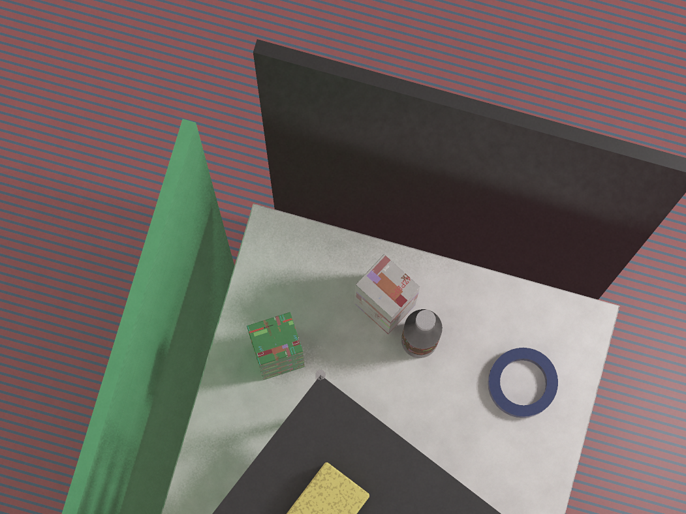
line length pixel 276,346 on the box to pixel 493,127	0.51 m
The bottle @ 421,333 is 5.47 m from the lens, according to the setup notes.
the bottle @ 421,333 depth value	5.47 m
